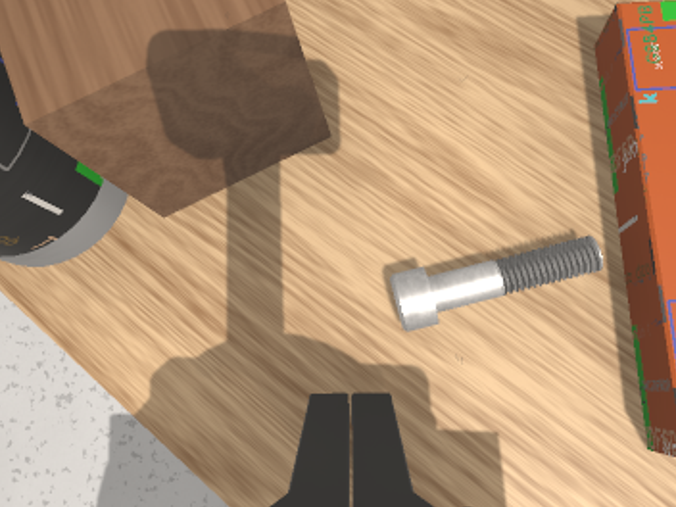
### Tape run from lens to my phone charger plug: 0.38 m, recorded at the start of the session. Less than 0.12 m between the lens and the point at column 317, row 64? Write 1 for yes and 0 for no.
0

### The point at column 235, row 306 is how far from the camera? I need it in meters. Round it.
approx. 0.17 m

